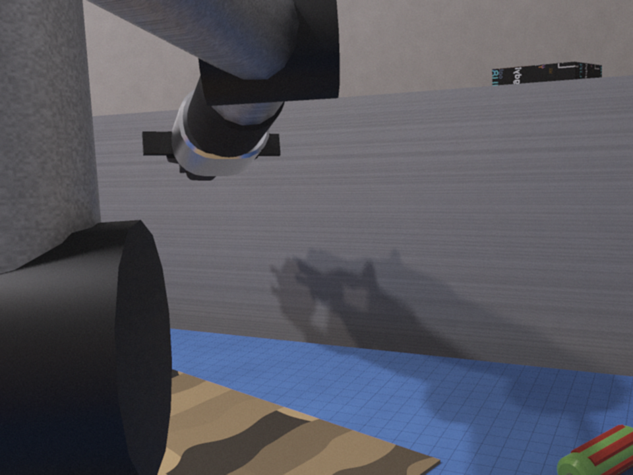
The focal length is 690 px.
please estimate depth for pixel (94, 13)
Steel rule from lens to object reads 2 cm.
Roughly 246 cm. The 2 cm figure must have the wrong number or unit.
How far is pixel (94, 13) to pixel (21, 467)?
about 256 cm
